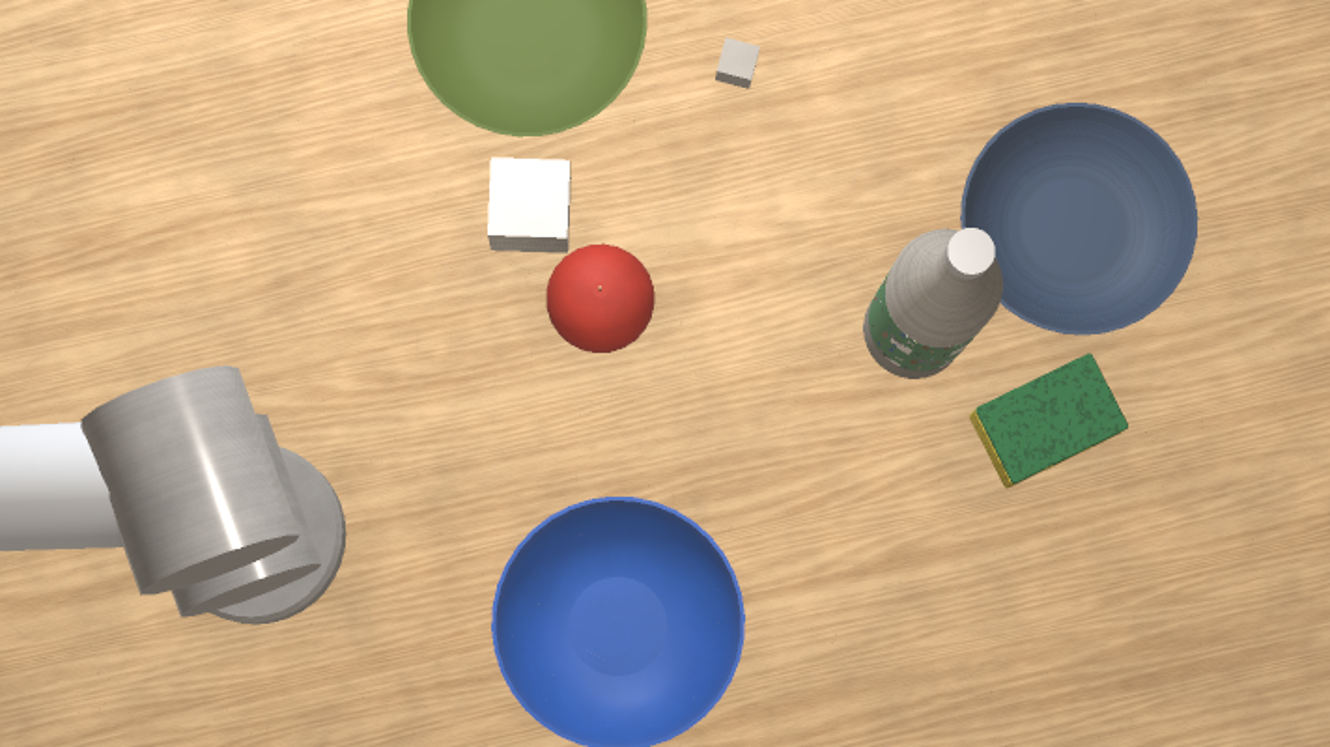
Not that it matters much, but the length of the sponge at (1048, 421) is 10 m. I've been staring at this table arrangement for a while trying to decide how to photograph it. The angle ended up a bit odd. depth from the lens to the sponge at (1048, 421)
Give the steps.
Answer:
10 m can't be right, so I'll go by the picture.
True size ≈ 10.1 cm
Edges: (986, 451), (1108, 390)
Apparent size = √((1108 - 986)² + (451 - 390)²) = 136 px
Focal length ≈ 2520 px
Depth = focal length · true size / apparent size = 2520 · 10.1 / 136 = 187.1 cm
